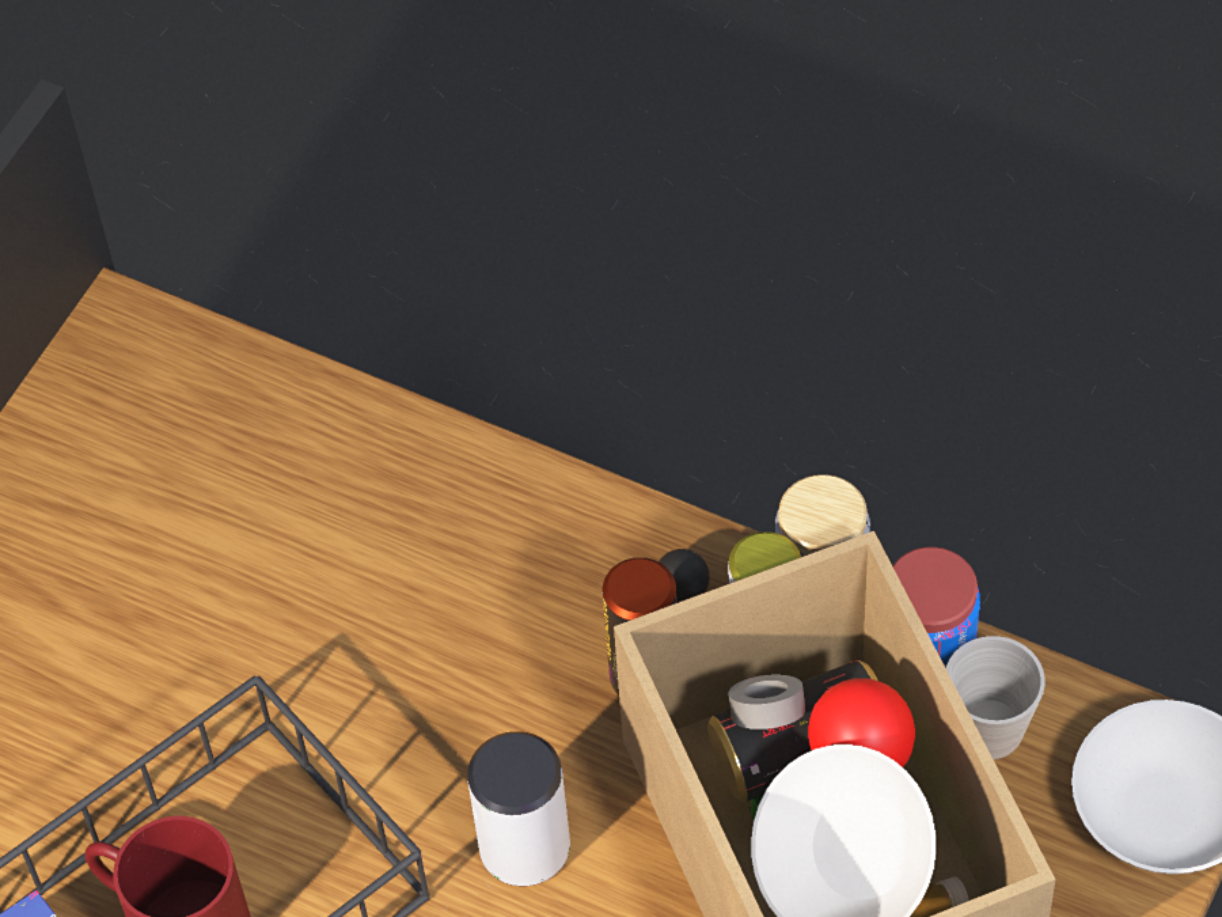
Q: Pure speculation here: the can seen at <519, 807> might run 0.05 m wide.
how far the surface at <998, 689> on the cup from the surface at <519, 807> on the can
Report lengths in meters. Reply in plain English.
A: Straight-line distance, the surface at <998, 689> on the cup to the surface at <519, 807> on the can: 0.39 m.
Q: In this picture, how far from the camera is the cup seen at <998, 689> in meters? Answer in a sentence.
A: The distance from the camera to the cup seen at <998, 689> is 2.57 m.
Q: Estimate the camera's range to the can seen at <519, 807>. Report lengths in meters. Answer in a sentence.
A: Relative to the camera, the can seen at <519, 807> sits at a depth of 2.39 m.
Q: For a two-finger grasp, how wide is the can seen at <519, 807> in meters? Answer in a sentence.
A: Edge to edge, the can seen at <519, 807> spans 0.06 m.
